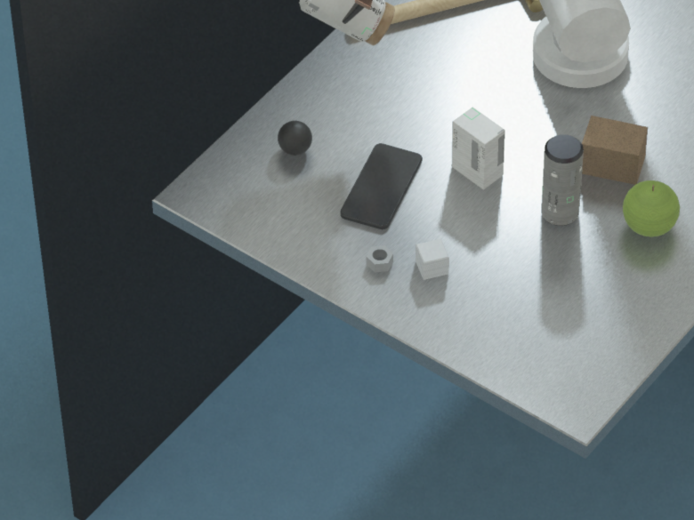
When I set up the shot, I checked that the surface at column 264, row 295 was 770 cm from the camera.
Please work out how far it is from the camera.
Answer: Based on your figure, 770 cm.
